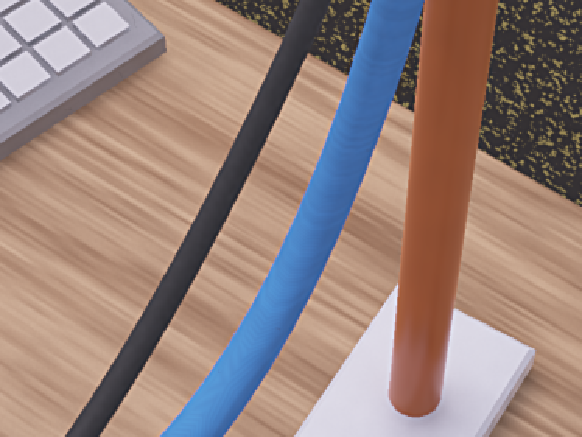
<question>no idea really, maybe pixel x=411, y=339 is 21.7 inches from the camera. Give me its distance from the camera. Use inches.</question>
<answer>Close to 23.7 inches.</answer>
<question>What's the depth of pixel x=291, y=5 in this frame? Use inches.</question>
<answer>About 42.7 inches.</answer>
